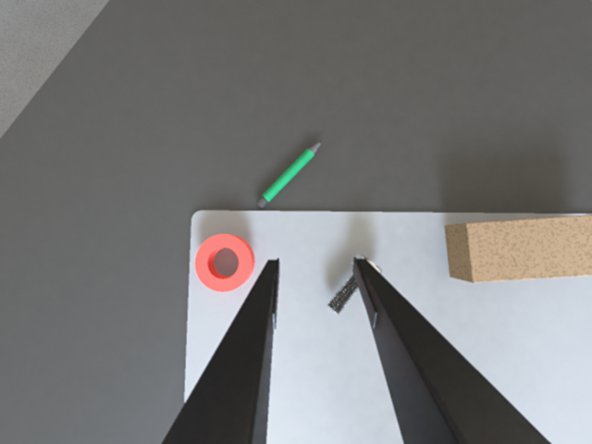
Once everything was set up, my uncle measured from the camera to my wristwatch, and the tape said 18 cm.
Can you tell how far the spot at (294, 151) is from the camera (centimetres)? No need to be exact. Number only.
29
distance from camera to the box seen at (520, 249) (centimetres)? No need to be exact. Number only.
24
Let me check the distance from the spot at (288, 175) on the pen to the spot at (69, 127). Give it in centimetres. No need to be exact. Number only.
26
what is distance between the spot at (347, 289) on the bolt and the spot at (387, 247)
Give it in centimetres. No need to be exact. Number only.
6
